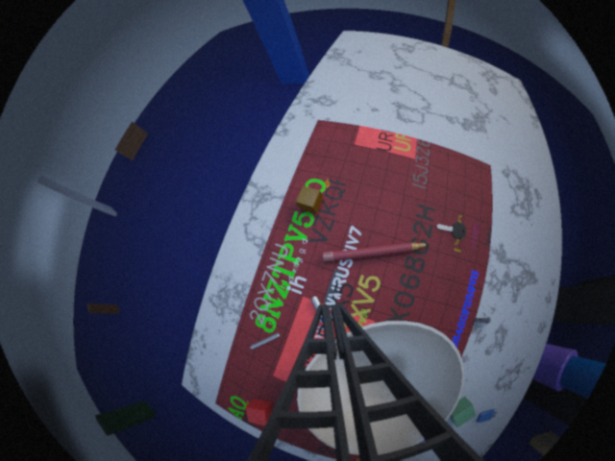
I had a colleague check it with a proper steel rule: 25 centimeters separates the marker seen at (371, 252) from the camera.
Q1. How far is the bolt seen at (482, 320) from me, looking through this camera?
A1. approximately 19 centimeters

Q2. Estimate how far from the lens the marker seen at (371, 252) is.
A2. 25 centimeters

